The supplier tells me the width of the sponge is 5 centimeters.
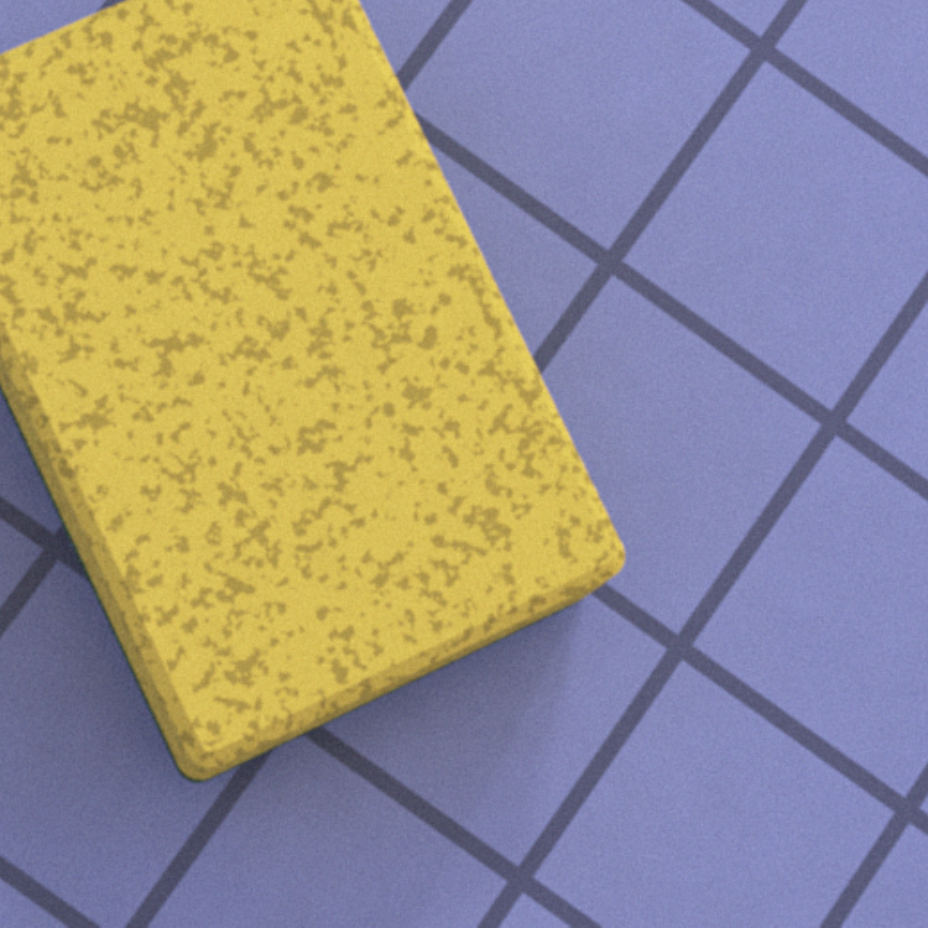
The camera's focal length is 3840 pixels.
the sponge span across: 5 centimeters
